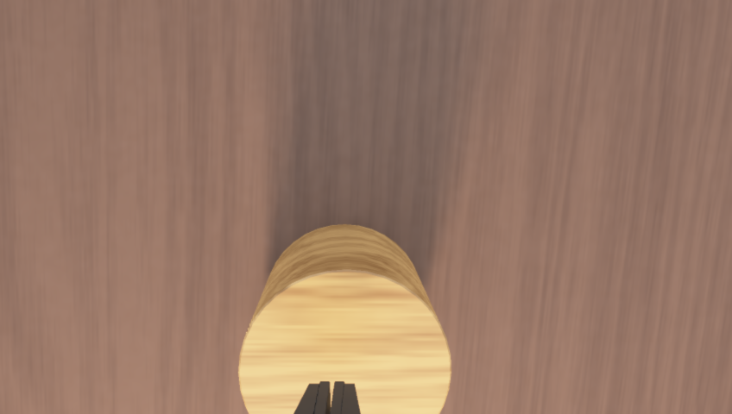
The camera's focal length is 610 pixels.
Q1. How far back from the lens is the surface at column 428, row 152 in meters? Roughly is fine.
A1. 0.21 m

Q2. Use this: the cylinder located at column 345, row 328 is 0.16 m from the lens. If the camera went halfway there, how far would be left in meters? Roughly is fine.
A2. 0.08 m

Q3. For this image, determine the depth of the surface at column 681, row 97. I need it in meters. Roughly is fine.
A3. 0.21 m

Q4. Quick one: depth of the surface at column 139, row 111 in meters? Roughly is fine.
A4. 0.21 m

